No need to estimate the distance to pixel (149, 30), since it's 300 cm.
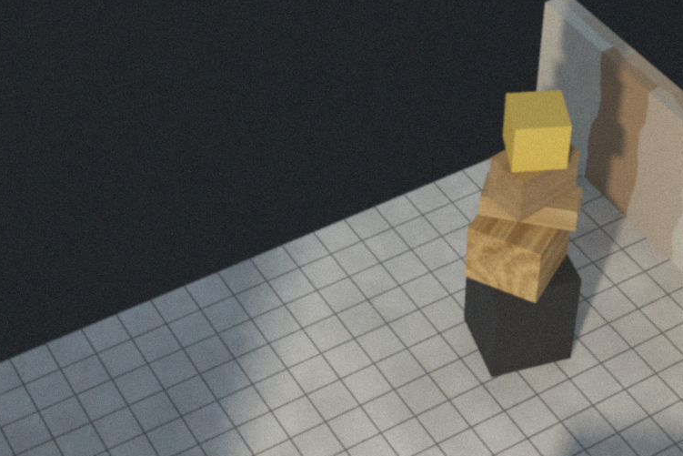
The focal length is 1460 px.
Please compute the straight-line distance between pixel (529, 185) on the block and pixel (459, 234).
roughly 23.2 cm
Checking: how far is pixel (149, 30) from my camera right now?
300 cm
